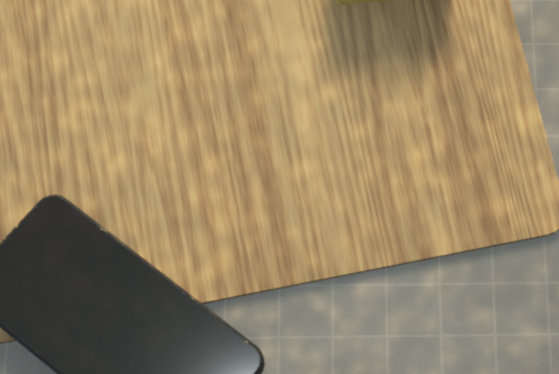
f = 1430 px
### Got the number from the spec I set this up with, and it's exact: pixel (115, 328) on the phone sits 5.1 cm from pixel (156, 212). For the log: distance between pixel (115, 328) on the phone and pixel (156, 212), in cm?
5.1 cm.

